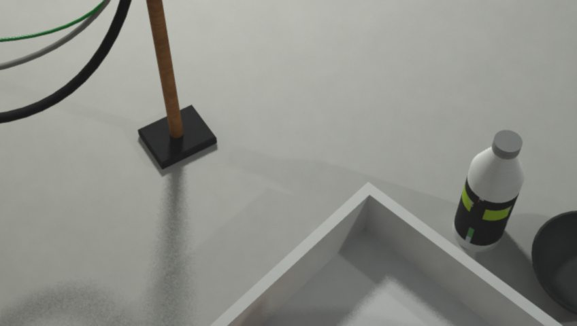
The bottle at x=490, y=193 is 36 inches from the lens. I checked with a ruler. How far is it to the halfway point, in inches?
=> 18 inches
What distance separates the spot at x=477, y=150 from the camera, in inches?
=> 43.4 inches
